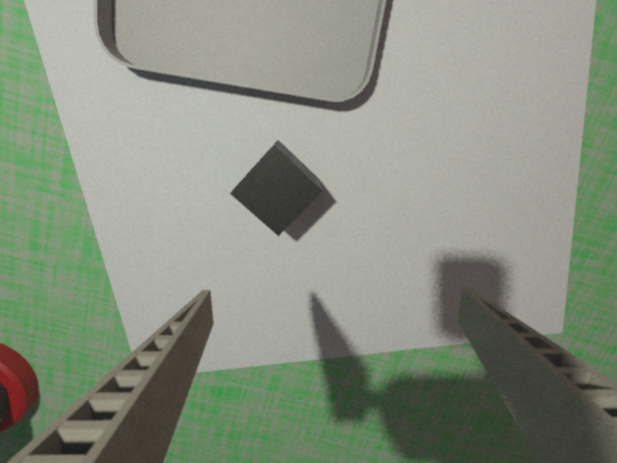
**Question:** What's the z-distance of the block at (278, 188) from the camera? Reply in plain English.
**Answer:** Depth: 0.257 m.

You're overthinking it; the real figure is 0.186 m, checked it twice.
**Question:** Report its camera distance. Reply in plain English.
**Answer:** The depth is 0.186 m.

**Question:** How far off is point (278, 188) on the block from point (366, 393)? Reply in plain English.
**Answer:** It comes to 0.164 m.

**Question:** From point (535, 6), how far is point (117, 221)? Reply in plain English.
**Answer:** Straight line: 0.252 m.

